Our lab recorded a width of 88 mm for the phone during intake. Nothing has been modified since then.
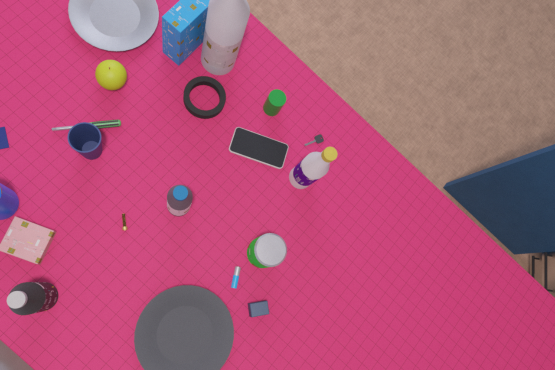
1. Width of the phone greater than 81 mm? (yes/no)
Yes.
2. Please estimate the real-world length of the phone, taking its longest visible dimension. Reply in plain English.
184 mm.
